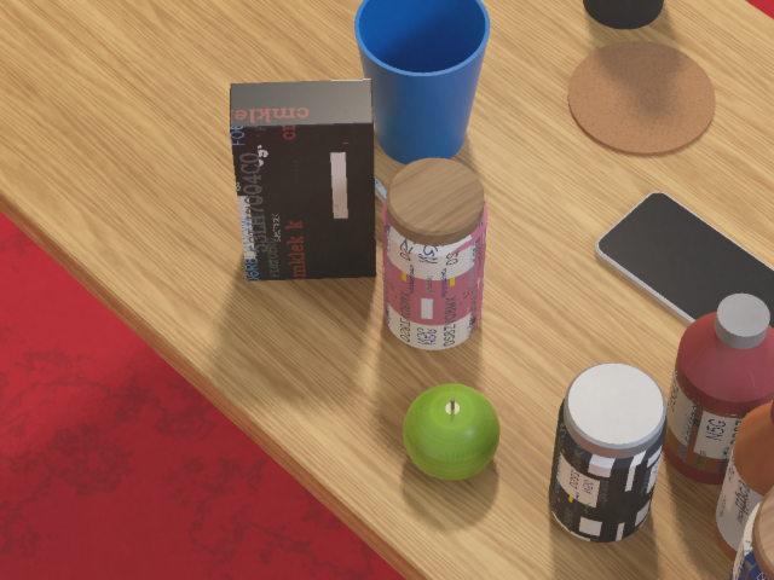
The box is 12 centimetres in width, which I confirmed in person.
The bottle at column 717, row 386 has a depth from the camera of 158 centimetres.
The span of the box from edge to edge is 12 centimetres.
